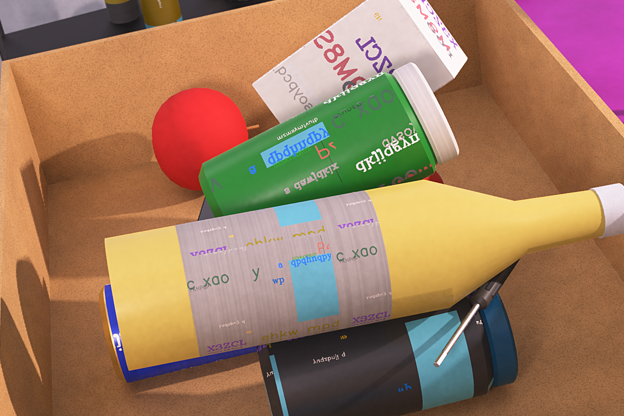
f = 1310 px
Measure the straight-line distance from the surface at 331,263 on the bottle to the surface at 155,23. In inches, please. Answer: 68 in.
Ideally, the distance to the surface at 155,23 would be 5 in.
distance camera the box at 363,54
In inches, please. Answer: 35 in.
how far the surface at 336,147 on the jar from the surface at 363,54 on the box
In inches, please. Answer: 5 in.
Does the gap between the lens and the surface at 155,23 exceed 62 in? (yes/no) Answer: Yes.
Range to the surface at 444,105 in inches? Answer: 44 in.
